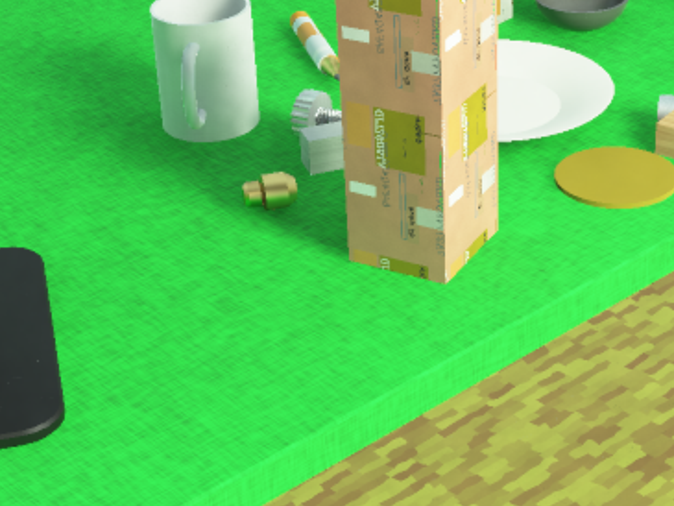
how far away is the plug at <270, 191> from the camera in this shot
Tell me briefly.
1.172 metres or so.

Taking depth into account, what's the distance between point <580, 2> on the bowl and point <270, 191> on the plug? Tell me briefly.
Around 0.44 metres, point to point.

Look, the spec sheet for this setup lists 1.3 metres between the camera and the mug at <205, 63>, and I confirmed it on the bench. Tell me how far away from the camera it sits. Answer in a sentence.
That's 1.3 metres.

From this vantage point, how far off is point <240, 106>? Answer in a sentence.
That's 1.33 metres.

